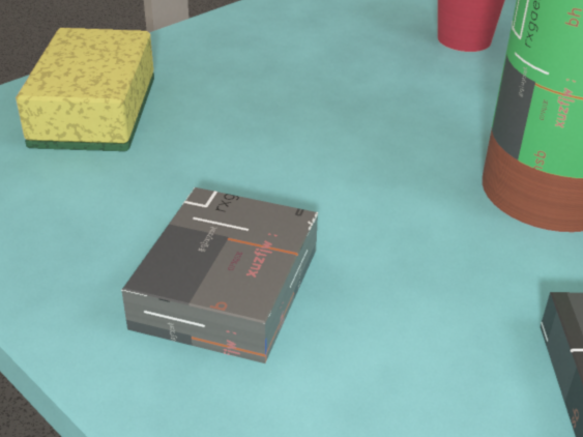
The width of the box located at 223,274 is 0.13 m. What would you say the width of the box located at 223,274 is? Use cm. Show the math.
Actual size = 13.0 cm, as given
No estimate is needed, so the answer is 13.0 cm.
